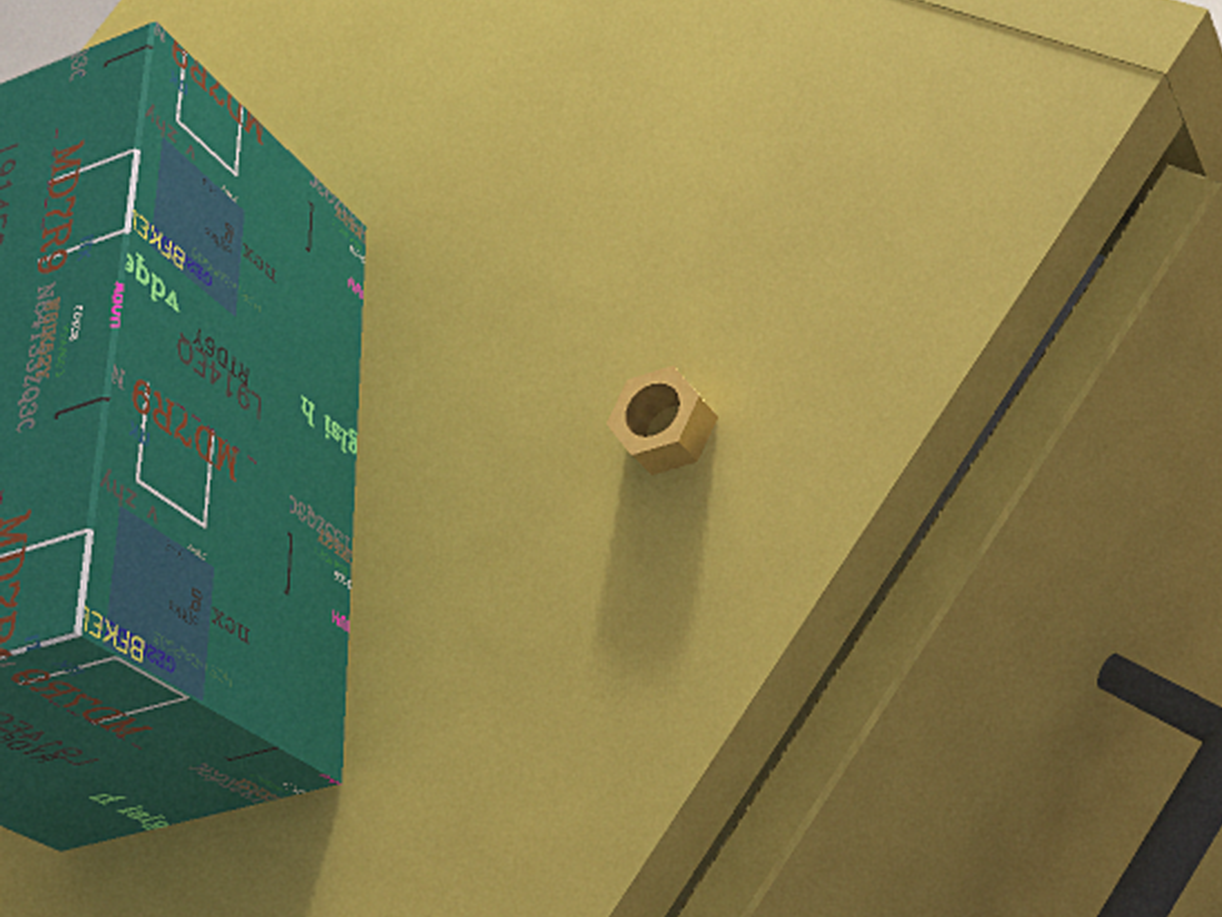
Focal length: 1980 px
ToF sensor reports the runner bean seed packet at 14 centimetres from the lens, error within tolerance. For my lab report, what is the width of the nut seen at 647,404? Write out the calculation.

Depth ~ 35.5 cm
Edges: (627, 380), (697, 461)
Apparent size = sqrt((697 - 627)**2 + (461 - 380)**2) = 107 px
Physical size = depth * apparent size / focal length = 35.5 * 107 / 1980 = 1.9 cm
